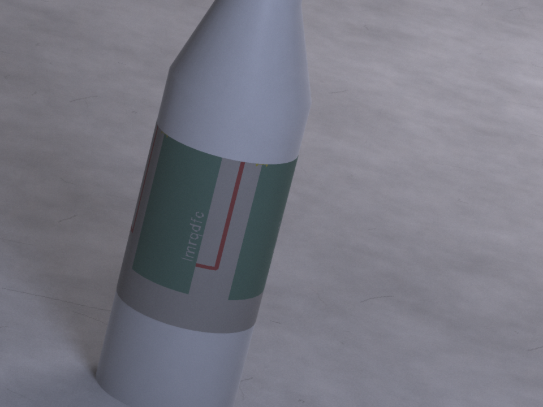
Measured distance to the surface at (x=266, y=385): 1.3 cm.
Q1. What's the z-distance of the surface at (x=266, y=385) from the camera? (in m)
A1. I think there's been a mix-up: it looks like 1.31 m, not 1.3 cm.

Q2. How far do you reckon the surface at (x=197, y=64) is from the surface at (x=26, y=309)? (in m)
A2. That's roughly 0.17 m.

